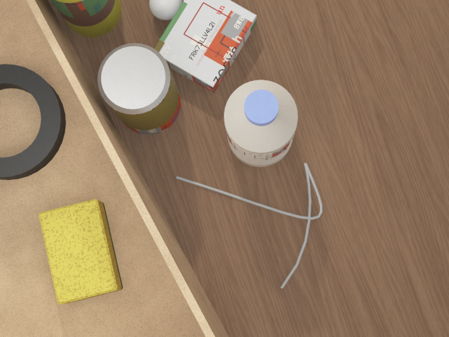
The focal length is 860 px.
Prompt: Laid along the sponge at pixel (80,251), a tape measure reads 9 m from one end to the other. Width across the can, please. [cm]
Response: 6 cm

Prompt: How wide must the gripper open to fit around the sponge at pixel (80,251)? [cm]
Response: 6 cm

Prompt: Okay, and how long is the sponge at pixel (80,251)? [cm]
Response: Roughly 9 cm. The 9 m figure must have the wrong number or unit.

